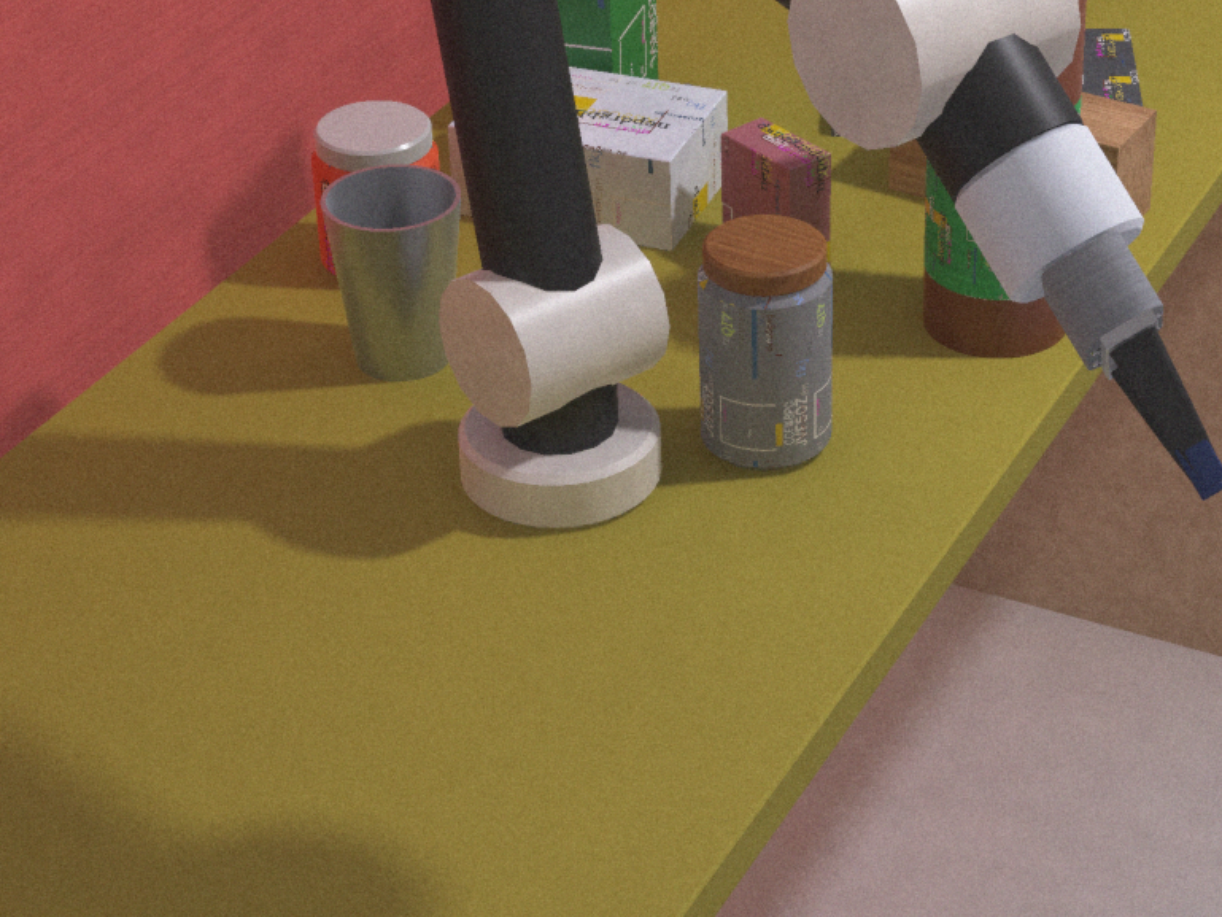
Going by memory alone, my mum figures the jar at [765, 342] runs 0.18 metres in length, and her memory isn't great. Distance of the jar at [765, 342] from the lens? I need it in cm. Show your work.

True span: about 14.0 cm
Endpoints: (765, 215), (765, 469)
Apparent span = 469 - 215 = 254 px
Focal length: about 2930 px
Distance from the camera = focal length * true span / apparent span = 2930 * 14.0 / 254 = 161.5 cm
